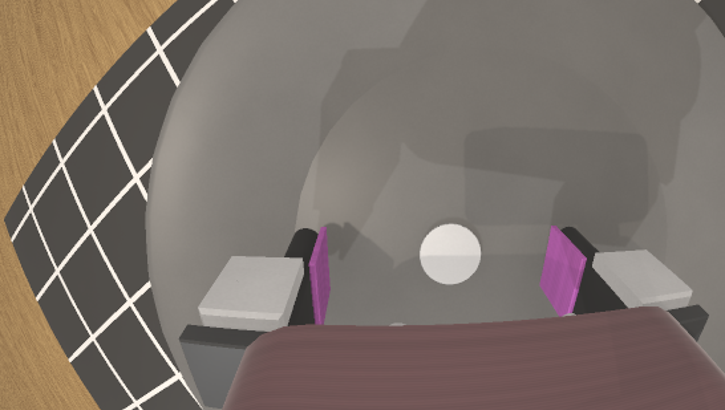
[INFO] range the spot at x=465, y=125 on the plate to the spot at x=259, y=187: 76 millimetres
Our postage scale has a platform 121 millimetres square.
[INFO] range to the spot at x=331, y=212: 138 millimetres
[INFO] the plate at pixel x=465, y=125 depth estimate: 130 millimetres
